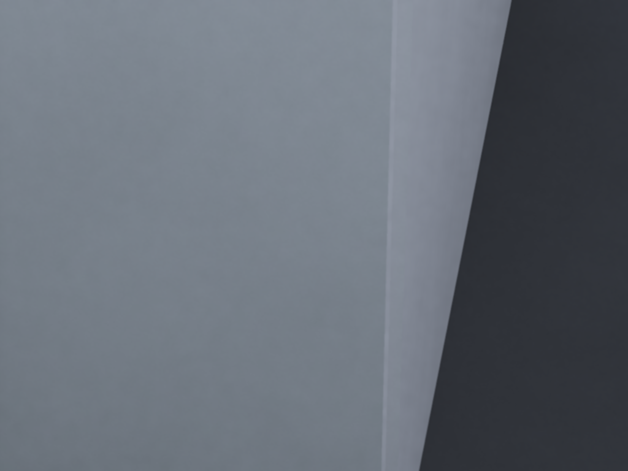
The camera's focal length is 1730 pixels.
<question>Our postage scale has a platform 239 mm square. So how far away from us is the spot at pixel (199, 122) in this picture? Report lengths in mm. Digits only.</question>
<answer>408</answer>
